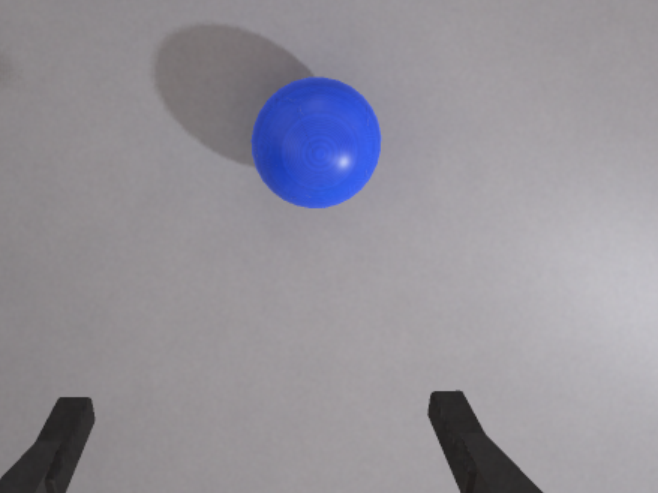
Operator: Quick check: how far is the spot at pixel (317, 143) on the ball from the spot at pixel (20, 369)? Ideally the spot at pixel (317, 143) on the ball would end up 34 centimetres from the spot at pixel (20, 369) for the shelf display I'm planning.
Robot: About 26 centimetres, straight-line.
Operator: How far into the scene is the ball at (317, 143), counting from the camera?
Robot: Approximately 23.5 centimetres.
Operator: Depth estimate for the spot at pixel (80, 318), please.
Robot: 32.4 centimetres.
